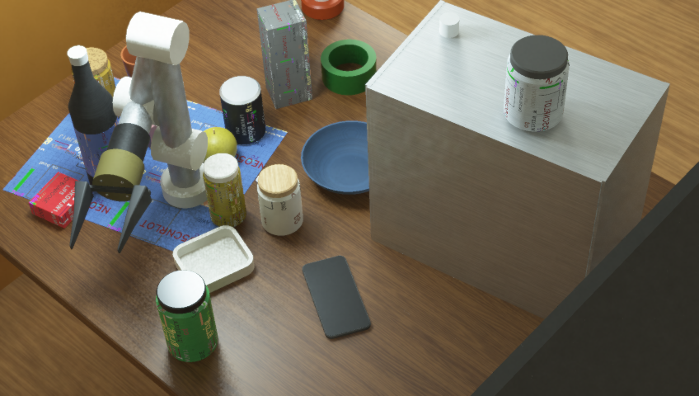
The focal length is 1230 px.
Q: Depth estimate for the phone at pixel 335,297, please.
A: 6.6 feet.
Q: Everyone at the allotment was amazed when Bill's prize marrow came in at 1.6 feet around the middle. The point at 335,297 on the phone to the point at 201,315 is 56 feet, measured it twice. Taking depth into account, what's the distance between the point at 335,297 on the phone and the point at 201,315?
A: I think there's been a mix-up: it looks like 0.8 feet, not 56 feet.
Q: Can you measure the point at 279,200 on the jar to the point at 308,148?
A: 0.6 feet.
